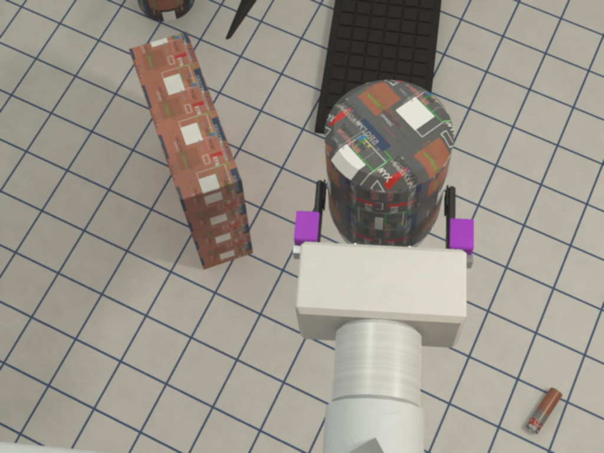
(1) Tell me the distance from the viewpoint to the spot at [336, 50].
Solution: approximately 103.3 cm
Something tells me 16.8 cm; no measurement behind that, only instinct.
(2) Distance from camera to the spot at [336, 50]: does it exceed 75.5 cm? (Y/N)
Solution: Y
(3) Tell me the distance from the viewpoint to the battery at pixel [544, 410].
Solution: approximately 88.8 cm
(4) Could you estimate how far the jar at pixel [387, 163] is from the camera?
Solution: approximately 52 cm
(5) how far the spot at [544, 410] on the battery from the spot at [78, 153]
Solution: approximately 58.9 cm
